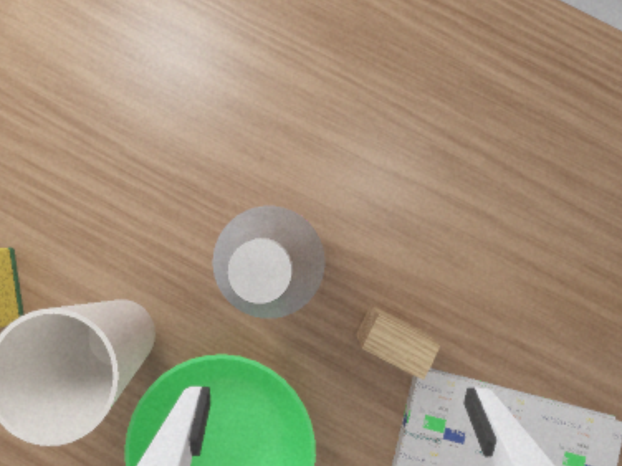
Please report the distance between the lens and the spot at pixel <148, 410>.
roughly 359 millimeters
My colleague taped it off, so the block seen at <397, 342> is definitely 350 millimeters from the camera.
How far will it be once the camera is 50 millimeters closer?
300 millimeters
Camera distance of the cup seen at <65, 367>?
roughly 350 millimeters
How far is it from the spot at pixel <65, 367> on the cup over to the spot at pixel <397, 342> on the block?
roughly 248 millimeters
